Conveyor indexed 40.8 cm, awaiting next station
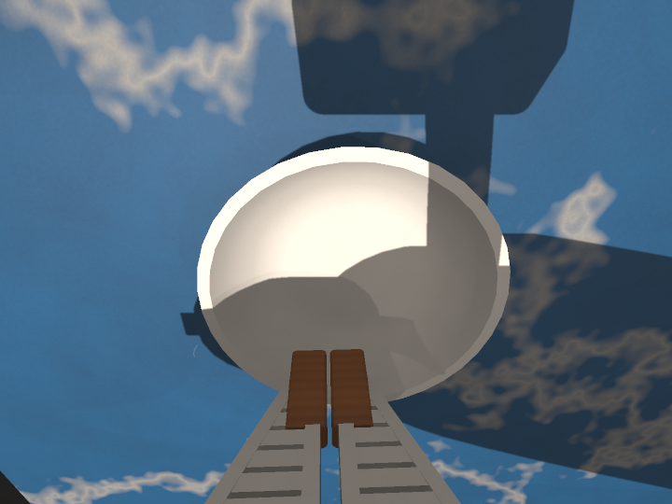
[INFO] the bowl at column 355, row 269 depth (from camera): 10.1 cm.
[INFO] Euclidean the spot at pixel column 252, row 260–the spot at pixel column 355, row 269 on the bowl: 3 cm.
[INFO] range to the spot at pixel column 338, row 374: 8.4 cm.
